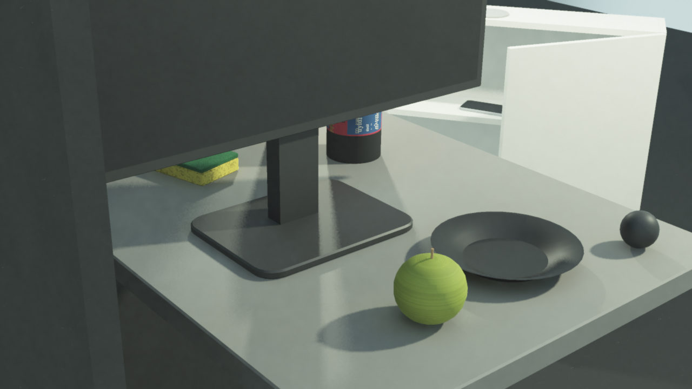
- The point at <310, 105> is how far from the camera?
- ~103.9cm
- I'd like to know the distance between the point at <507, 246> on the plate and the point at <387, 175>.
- ~24.5cm
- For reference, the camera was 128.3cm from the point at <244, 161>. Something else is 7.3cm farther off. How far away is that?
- 135.6cm
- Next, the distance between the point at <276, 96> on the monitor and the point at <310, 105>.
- ~4.9cm
